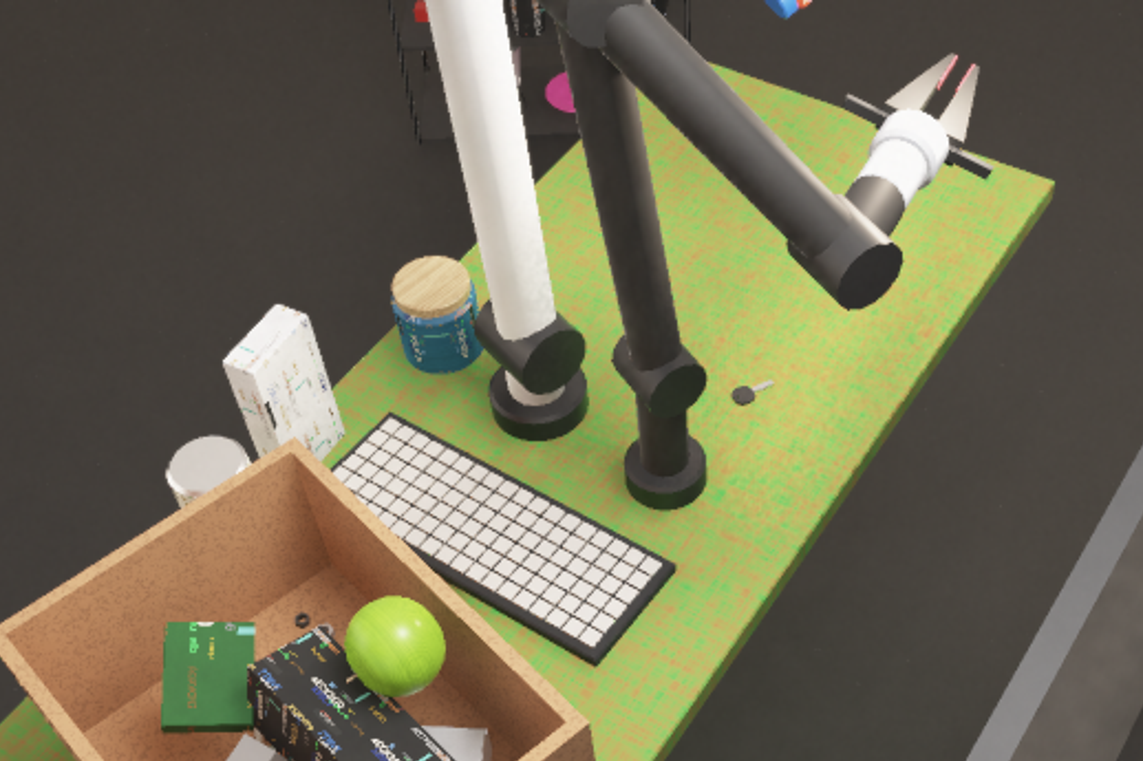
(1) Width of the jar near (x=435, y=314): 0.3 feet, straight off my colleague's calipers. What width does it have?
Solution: That's given as 0.3 feet.
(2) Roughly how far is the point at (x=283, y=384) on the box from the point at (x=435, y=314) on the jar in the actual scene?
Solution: It comes to 0.7 feet.
